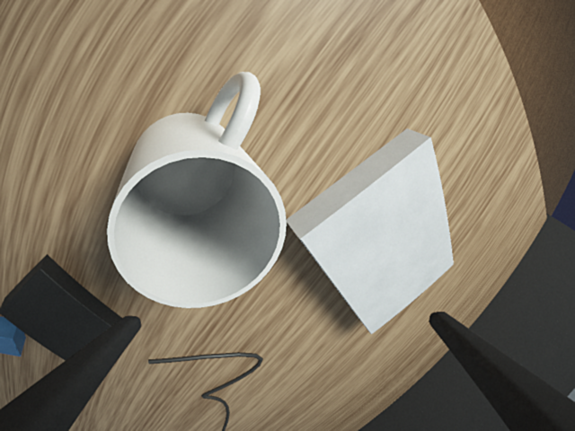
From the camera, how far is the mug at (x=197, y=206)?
8.9 inches.

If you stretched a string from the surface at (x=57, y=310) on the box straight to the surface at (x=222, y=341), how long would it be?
7.3 inches.

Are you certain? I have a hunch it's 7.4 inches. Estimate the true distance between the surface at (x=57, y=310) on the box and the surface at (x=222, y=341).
7.3 inches.

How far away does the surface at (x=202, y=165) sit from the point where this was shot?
8.4 inches.

